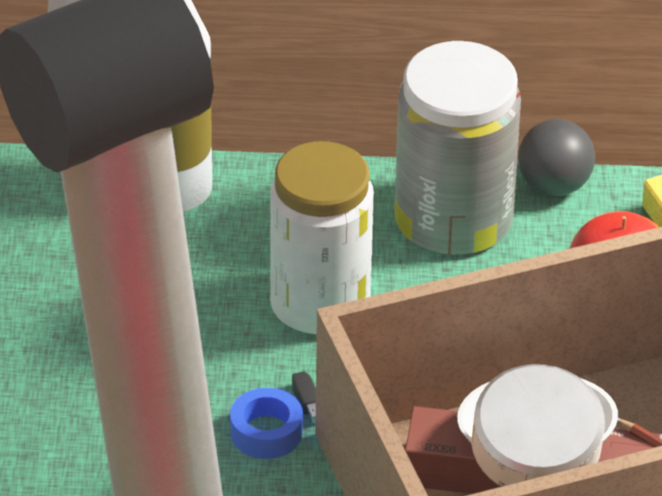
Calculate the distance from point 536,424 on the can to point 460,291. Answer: Roughly 0.13 meters.
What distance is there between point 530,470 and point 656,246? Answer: I get 0.23 meters.
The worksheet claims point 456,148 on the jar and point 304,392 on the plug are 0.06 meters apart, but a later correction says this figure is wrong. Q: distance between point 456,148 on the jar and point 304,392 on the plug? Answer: Approximately 0.2 meters.
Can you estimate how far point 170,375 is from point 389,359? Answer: I get 0.44 meters.
